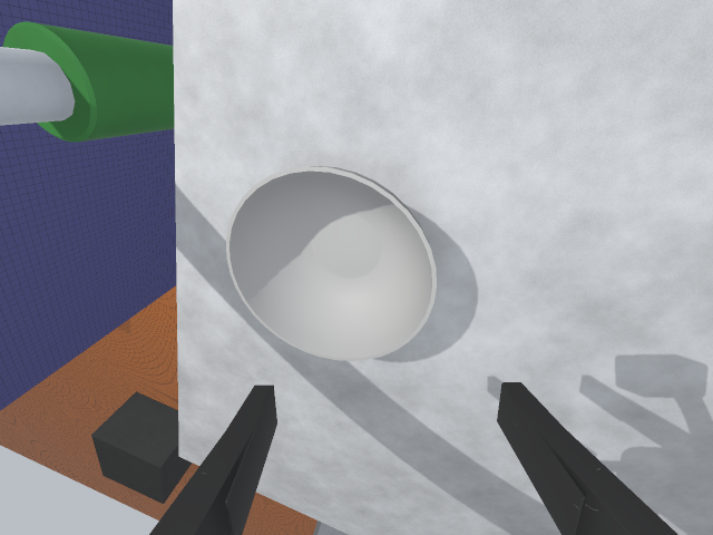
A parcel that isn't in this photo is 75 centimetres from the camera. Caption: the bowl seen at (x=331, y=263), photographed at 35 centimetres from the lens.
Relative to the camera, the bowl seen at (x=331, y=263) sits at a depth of 35 centimetres.
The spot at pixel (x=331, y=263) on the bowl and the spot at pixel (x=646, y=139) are 28.3 centimetres apart.
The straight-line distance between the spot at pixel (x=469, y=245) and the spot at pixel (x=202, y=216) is 29.7 centimetres.
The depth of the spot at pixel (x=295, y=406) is 49.7 centimetres.
